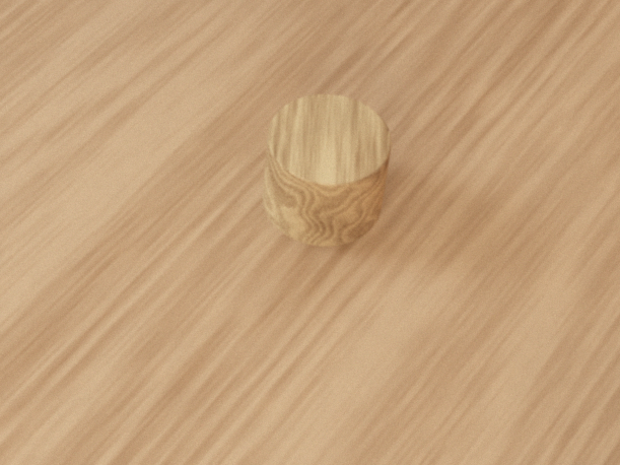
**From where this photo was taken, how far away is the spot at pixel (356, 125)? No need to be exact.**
50 cm

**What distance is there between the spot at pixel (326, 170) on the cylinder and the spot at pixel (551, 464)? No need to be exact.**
11 cm

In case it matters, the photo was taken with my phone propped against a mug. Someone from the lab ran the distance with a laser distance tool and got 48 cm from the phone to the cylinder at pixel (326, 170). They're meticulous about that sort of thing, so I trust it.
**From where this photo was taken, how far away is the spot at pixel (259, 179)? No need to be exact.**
51 cm

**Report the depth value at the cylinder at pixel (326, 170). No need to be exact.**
48 cm

